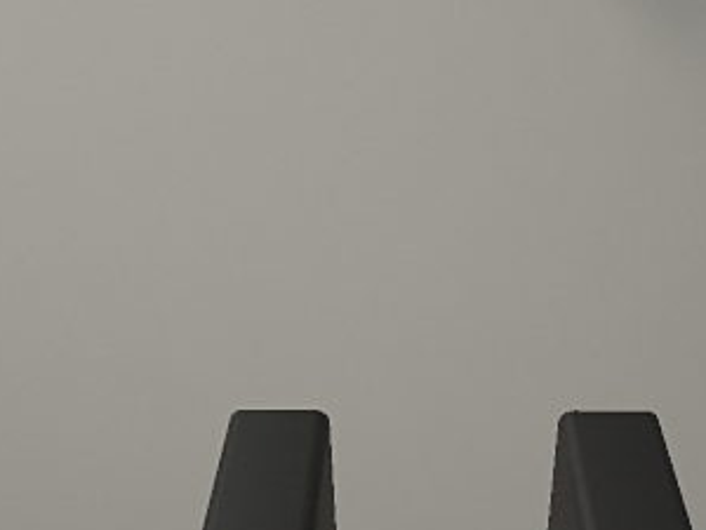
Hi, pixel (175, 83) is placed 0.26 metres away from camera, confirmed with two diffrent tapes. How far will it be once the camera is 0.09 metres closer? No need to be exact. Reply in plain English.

That comes to 0.17 metres.

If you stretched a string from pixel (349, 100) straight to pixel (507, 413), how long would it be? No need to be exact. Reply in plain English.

I get 0.09 metres.

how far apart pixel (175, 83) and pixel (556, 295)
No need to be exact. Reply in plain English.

0.12 metres

